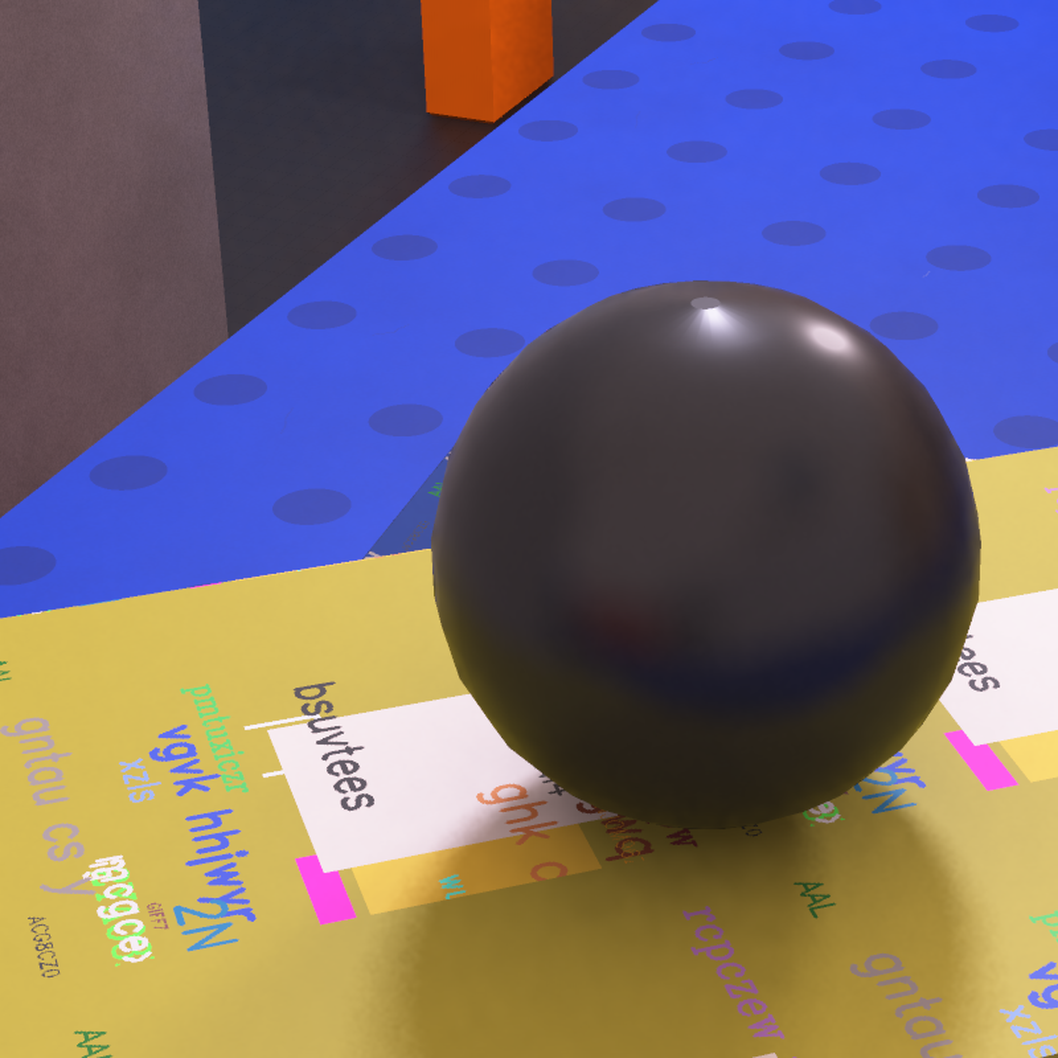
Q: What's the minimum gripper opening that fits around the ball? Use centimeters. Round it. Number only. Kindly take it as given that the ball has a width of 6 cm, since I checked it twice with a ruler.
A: 6
